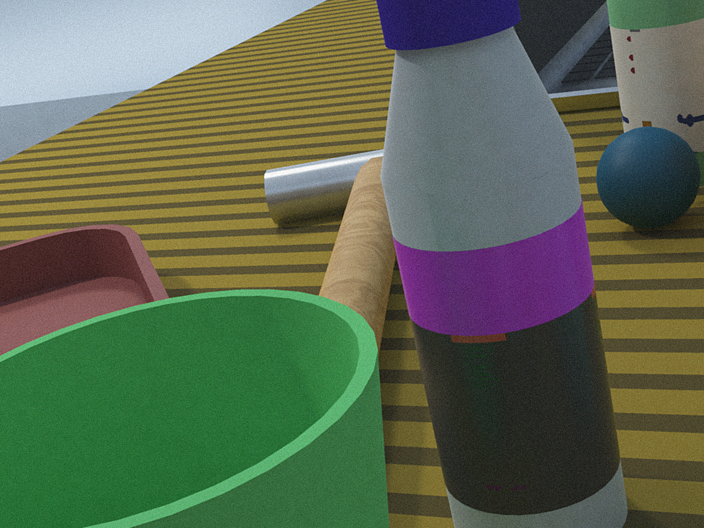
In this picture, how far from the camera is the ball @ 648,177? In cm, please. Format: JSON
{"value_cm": 44.2}

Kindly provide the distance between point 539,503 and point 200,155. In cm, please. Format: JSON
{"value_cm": 50.4}

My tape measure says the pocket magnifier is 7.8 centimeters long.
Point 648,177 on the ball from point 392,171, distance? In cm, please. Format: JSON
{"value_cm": 21.1}

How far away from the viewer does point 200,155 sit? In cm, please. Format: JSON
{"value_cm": 74}

